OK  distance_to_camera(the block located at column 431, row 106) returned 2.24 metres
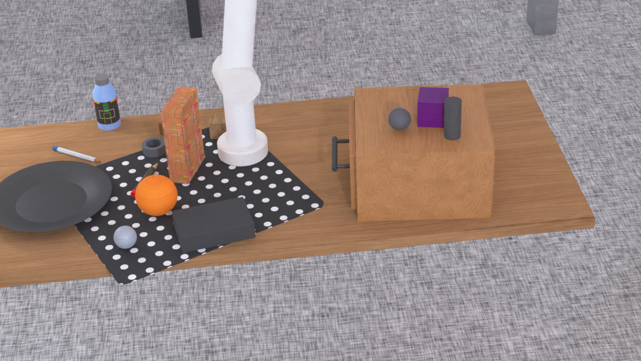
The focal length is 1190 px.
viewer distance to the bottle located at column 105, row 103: 2.56 metres
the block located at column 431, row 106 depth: 2.24 metres
